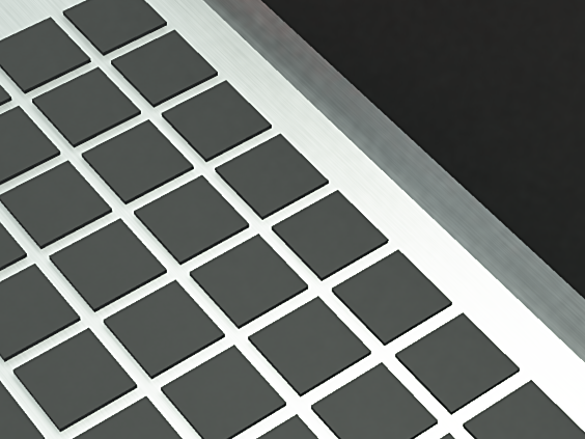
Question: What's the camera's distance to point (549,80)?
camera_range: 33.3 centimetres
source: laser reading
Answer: 33.3 centimetres

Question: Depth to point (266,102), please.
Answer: 37.7 centimetres

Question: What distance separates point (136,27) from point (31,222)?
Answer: 5.9 centimetres

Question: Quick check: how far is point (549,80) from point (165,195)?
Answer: 8 centimetres

